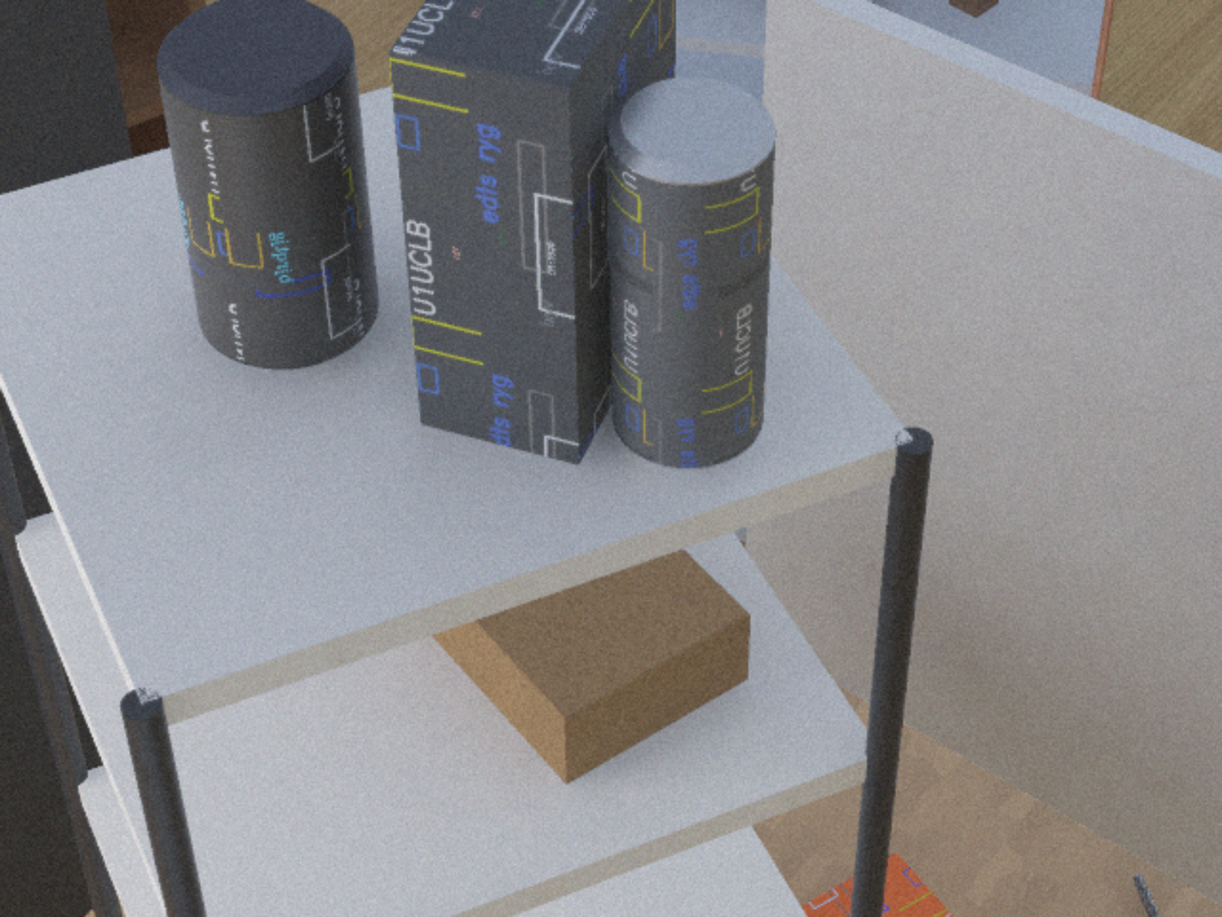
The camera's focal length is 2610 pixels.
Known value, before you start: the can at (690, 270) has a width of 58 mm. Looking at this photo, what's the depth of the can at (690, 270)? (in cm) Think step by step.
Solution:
Actual span = 5.8 cm (as stated)
Opposite edges: (610, 273), (768, 273)
Span in pixels = 768 - 610 = 158 px
Depth = focal length * actual span / span in pixels = 2610 * 5.8 / 158 = 95.8 cm
